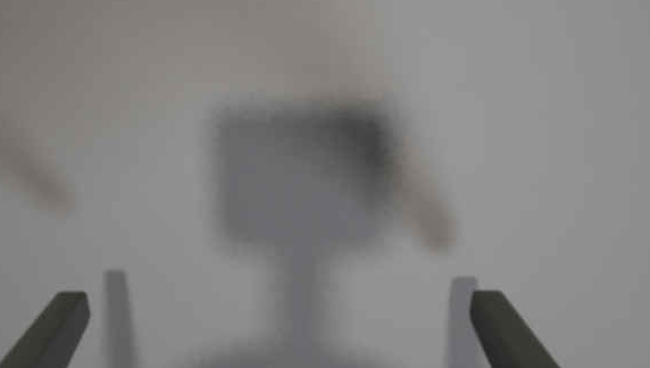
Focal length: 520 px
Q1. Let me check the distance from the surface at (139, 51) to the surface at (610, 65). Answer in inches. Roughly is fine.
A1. approx 4 inches

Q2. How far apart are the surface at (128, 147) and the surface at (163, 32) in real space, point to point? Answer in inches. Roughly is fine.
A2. That's roughly 1 inch.

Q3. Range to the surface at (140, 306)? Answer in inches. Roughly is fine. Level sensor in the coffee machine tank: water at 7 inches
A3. 5 inches from the camera.

